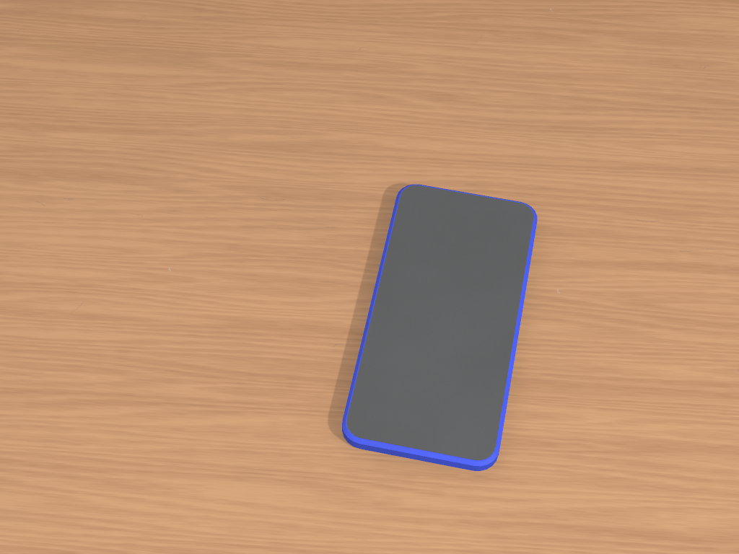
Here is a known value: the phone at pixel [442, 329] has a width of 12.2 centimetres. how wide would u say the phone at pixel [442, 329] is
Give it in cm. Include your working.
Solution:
Real span ~ 12.2 cm (from the question)
No estimate is needed, so the answer is 12.2 cm.
